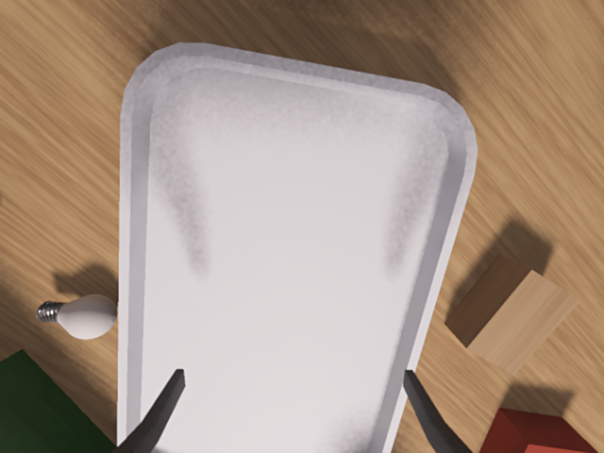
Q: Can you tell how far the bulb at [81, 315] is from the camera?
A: The bulb at [81, 315] sits 15.4 cm from the camera.
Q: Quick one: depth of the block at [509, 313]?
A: In camera coordinates, the block at [509, 313] has a depth of 15.6 cm.
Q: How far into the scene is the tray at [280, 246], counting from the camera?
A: The distance from the camera to the tray at [280, 246] is 16.7 cm.
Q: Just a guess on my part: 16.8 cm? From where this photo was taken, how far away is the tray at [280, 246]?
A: The z-distance from the camera to the tray at [280, 246] is 16.7 cm.
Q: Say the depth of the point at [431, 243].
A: The z-distance from the camera to the point at [431, 243] is 16.3 cm.
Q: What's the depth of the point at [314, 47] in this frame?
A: The distance between the lens and the point at [314, 47] is 14.5 cm.
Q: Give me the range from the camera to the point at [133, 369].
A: Relative to the camera, the point at [133, 369] sits at a depth of 17.4 cm.
